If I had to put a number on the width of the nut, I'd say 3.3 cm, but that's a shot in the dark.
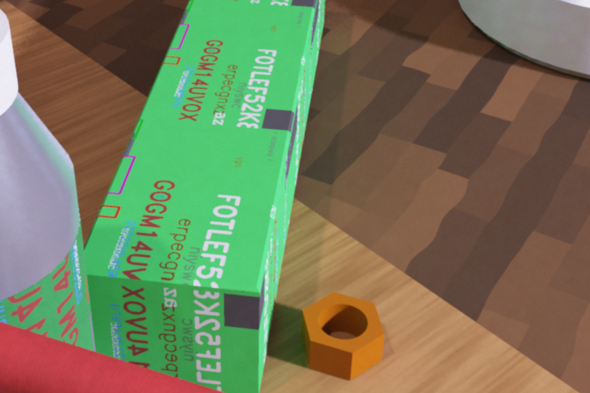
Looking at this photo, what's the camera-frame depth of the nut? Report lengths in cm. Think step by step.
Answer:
Actual span ≈ 2.1 cm
Edges: (301, 332), (383, 340)
Span in the image = √((383 − 301)² + (340 − 332)²) = 82 px
Focal length ≈ 1000 px
Depth = focal length × actual span / span in the image = 1000 × 2.1 / 82 = 25.6 cm
